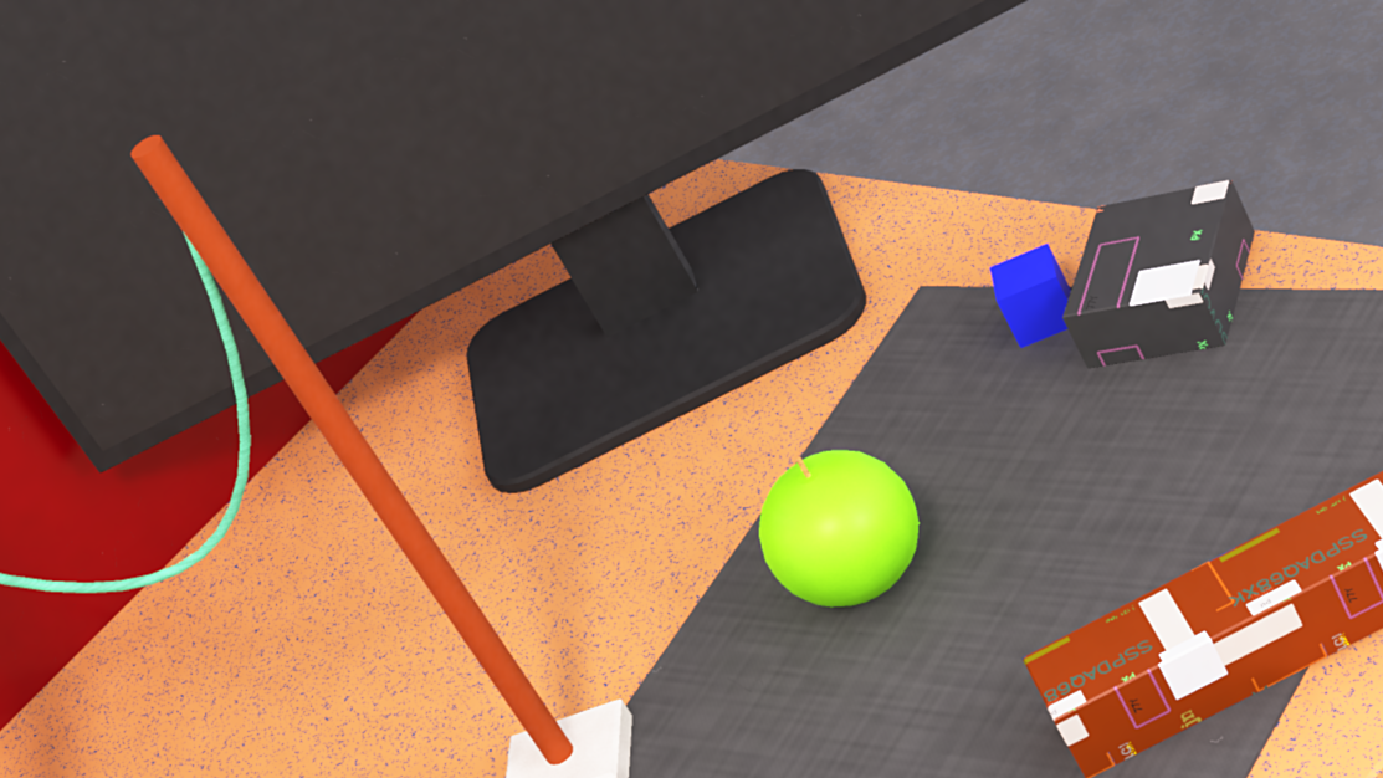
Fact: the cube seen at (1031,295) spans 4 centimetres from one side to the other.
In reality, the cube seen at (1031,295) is 4 centimetres wide.
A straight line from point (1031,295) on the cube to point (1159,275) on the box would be 9 centimetres long.
